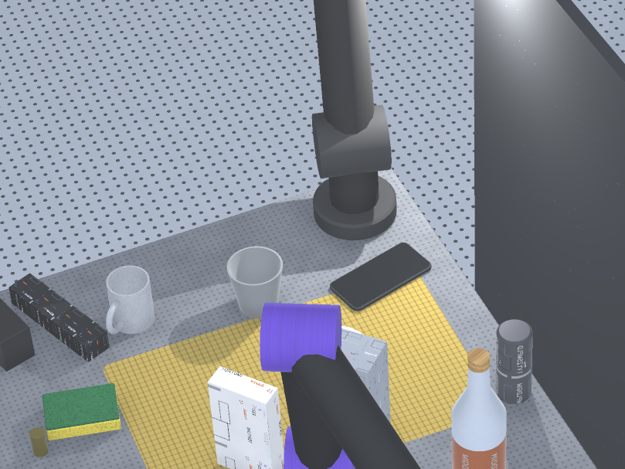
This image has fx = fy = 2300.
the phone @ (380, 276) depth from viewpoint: 3.63 m.
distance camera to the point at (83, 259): 5.03 m.
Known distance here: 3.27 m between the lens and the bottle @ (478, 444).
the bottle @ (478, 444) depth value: 3.27 m.
